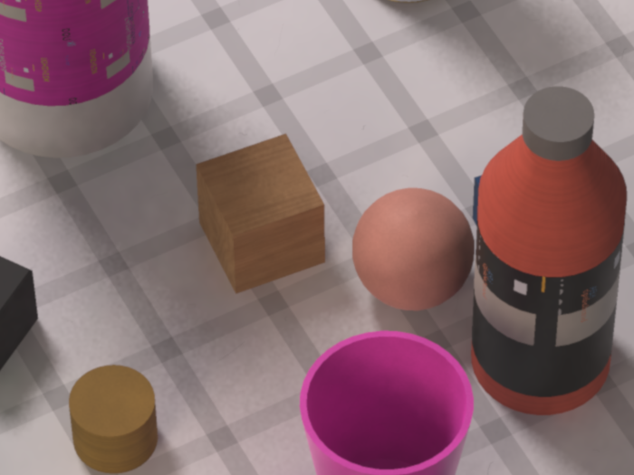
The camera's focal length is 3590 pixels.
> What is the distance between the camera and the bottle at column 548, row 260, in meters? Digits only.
1.54
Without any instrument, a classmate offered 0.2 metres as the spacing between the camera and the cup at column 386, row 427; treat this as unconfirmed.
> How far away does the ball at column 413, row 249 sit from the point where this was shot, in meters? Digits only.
1.63
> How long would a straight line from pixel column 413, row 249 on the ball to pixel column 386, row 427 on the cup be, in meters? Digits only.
0.08
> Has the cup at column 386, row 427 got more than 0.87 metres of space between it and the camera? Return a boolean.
True
